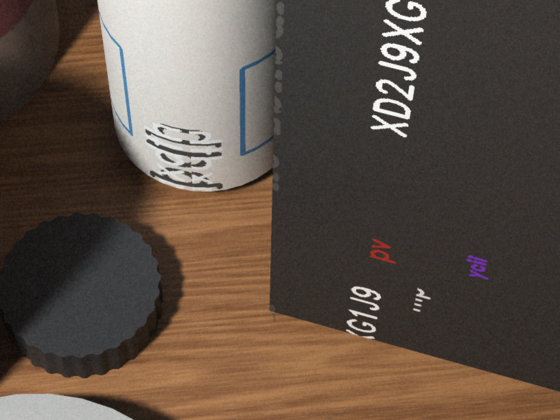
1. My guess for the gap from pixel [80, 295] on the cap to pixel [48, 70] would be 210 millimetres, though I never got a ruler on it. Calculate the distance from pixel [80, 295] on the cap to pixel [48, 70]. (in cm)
9.5 cm
